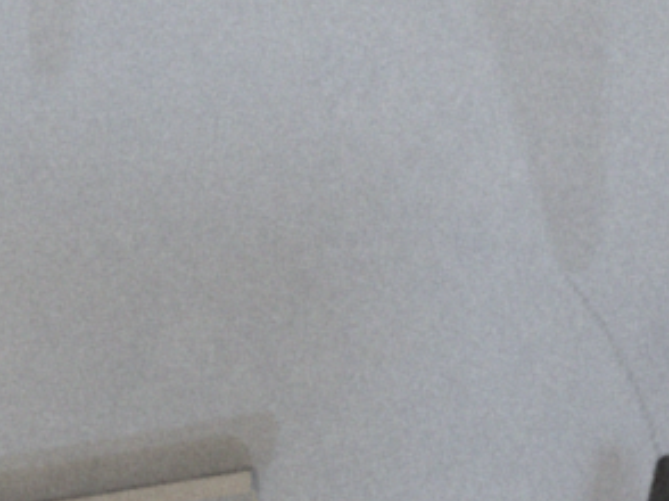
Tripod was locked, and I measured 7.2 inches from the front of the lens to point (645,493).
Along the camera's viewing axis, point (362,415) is 6.9 inches out.
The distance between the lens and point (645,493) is 7.2 inches.
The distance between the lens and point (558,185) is 6.2 inches.
